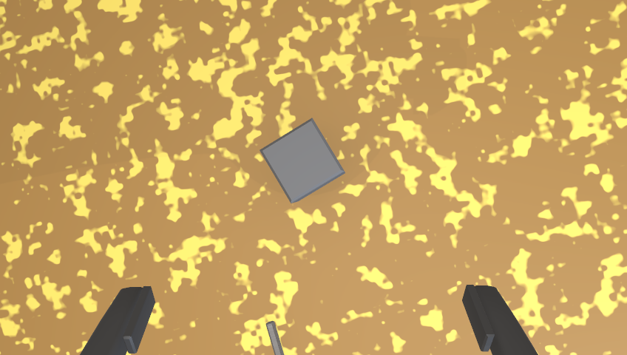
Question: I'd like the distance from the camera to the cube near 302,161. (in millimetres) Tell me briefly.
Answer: Maybe 201 mm.

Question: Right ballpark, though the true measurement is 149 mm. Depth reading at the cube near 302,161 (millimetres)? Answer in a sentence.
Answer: It's 149 mm.

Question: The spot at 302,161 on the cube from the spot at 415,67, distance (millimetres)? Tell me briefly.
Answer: Straight line: 59 mm.

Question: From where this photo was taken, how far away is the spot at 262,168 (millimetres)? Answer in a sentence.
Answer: The depth is 172 mm.

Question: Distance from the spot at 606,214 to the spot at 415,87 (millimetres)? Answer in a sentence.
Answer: It comes to 83 mm.

